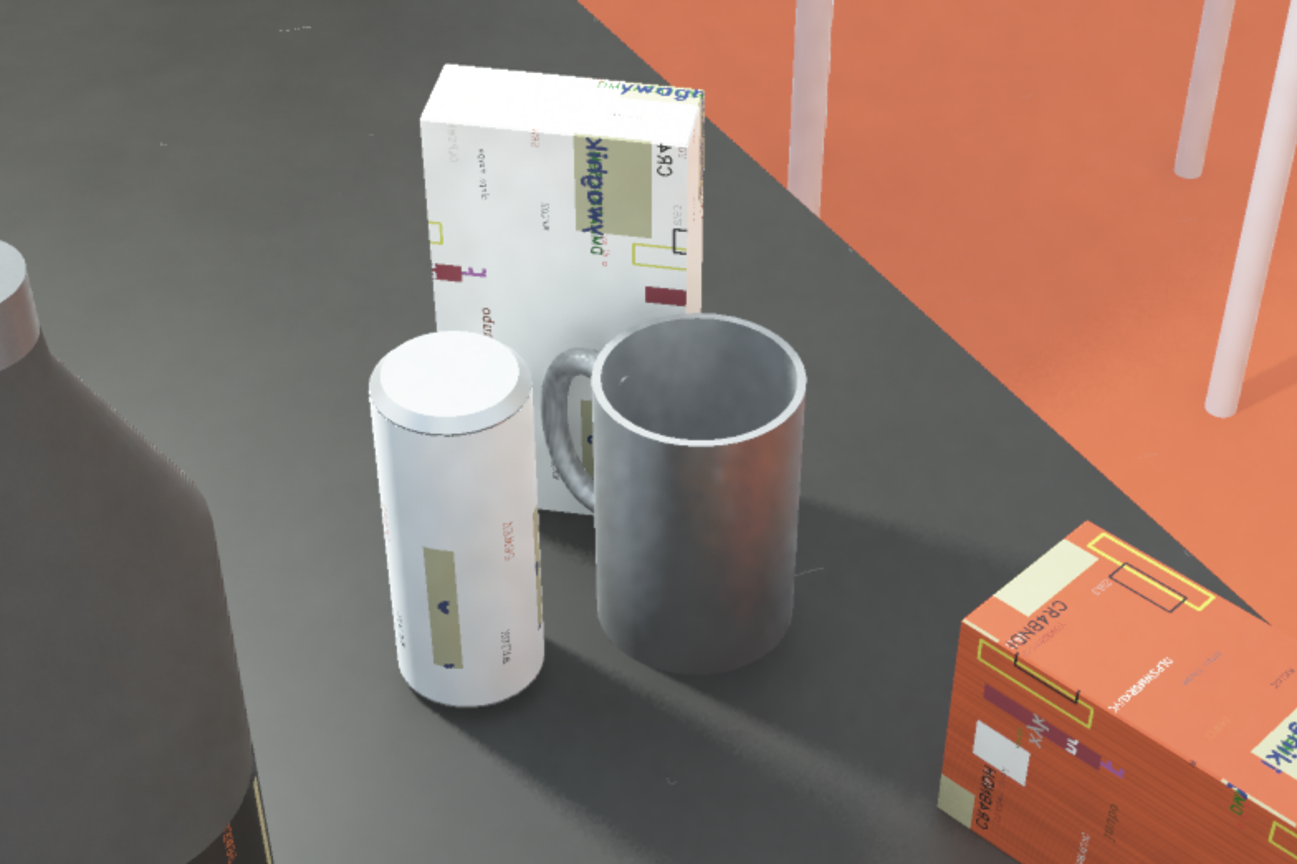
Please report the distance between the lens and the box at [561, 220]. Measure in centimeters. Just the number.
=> 81.1
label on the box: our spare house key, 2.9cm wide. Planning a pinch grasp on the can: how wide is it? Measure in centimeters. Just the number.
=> 5.1
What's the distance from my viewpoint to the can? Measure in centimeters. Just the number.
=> 76.2
